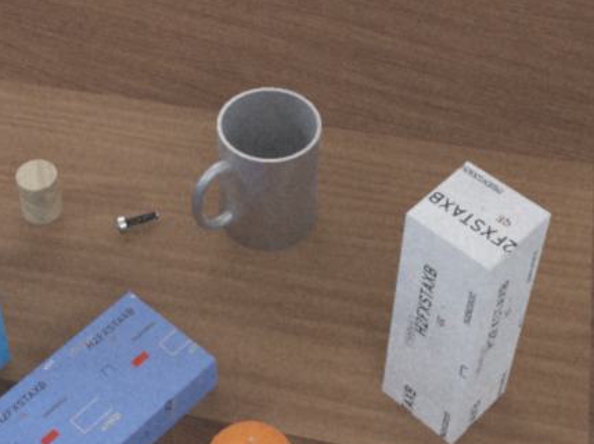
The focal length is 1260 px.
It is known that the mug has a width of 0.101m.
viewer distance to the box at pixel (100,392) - 1.057m
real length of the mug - 0.153m
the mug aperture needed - 0.101m
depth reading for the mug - 1.141m
